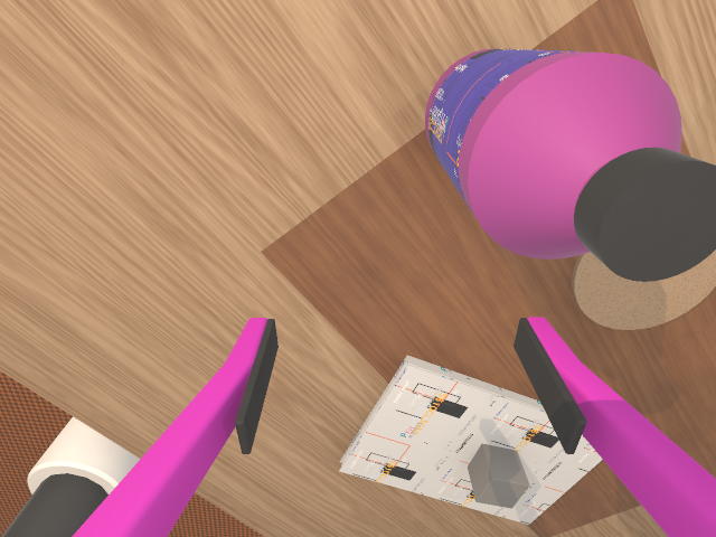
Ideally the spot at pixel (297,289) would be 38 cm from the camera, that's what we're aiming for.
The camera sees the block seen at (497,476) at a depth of 33 cm.
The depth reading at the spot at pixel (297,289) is 29.4 cm.
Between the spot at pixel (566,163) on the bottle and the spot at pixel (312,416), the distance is 31 cm.
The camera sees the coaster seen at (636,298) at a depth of 28.9 cm.
